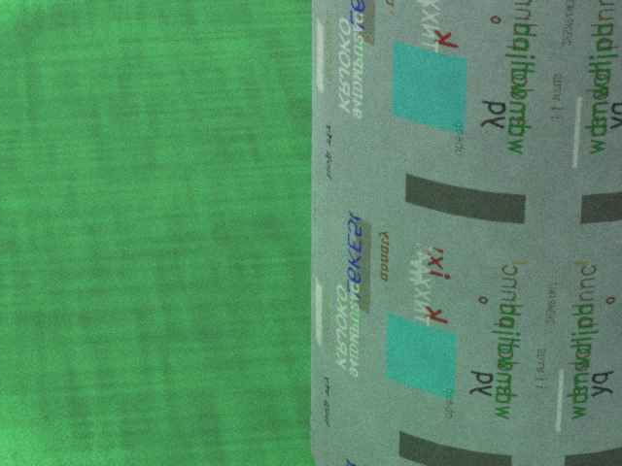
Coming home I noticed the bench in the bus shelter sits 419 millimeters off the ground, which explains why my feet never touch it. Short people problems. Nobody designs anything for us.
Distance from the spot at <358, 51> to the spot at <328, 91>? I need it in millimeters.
16 millimeters
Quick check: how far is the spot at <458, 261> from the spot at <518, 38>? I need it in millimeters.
45 millimeters
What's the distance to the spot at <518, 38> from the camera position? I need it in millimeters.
397 millimeters
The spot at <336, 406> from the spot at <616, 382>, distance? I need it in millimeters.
57 millimeters
